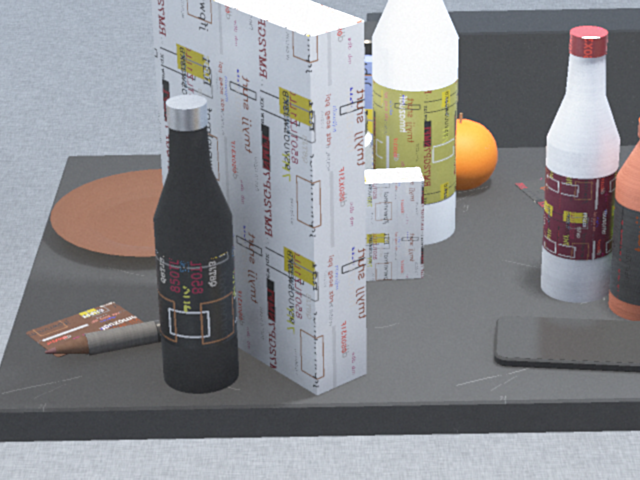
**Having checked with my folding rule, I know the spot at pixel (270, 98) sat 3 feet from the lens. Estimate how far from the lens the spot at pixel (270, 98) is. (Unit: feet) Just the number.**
3

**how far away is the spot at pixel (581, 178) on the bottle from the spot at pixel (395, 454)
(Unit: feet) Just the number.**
3.2

